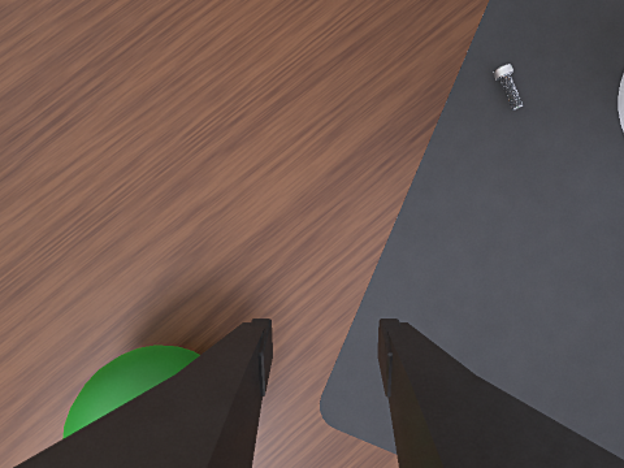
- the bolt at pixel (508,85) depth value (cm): 22
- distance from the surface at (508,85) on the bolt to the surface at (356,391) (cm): 17.8
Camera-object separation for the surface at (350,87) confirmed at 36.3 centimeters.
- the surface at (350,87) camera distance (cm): 36.3
